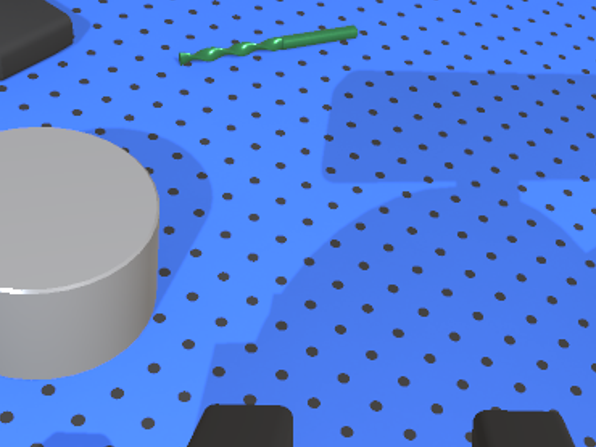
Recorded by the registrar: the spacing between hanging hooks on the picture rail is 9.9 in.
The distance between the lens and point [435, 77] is 10.5 in.
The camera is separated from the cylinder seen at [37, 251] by 6.6 in.
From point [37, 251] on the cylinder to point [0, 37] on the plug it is 3.5 in.
